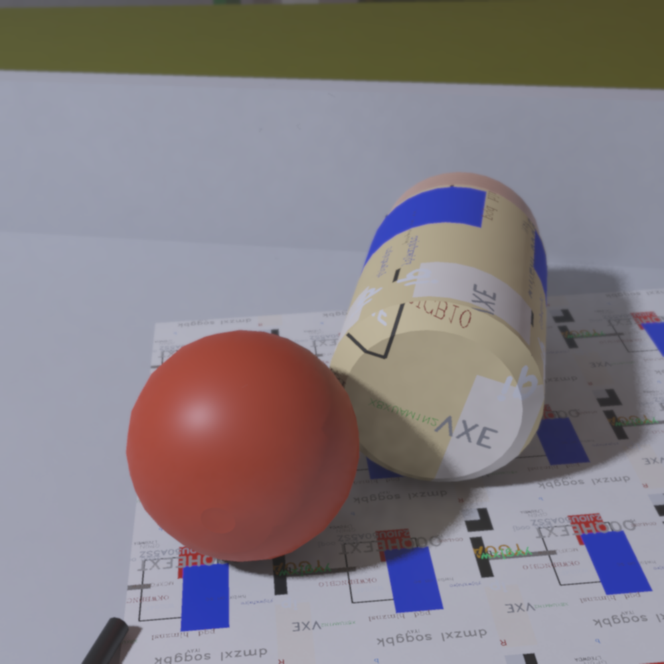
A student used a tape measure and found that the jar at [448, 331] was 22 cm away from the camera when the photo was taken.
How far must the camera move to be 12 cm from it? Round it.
10 cm
